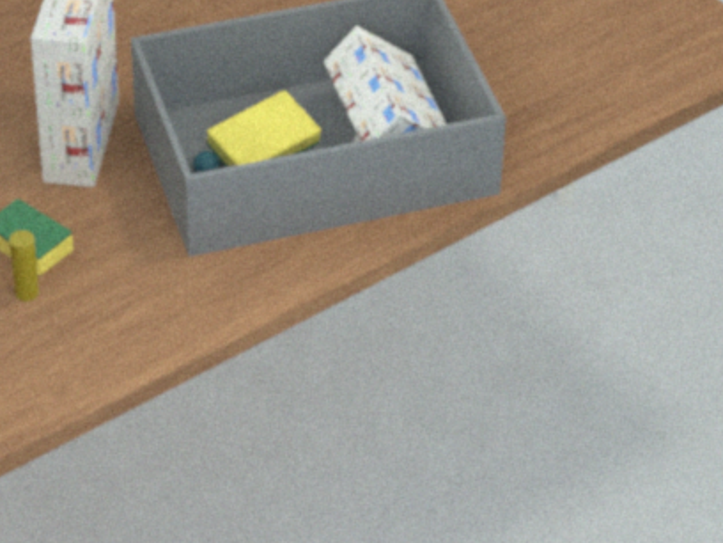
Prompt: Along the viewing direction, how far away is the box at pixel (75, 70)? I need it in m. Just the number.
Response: 3

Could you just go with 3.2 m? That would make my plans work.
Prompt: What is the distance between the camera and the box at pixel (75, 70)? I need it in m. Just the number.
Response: 3

